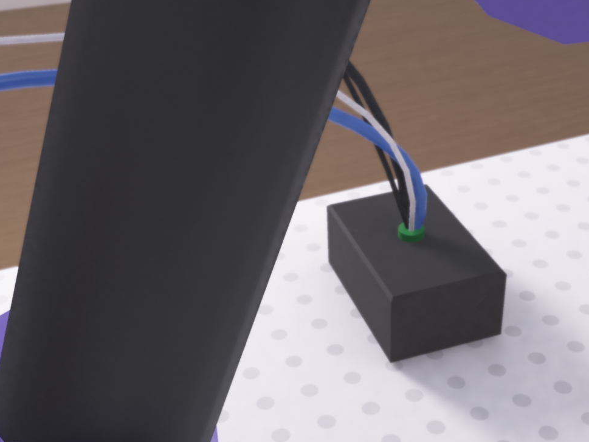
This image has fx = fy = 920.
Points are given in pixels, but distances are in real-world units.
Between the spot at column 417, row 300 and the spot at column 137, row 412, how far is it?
~11.4 inches
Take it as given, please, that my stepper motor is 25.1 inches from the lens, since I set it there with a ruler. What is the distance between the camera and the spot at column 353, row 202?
23 inches, roughly.
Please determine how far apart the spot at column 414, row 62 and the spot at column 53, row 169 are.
It's about 90.2 inches.
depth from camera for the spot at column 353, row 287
I'd say 22.3 inches.
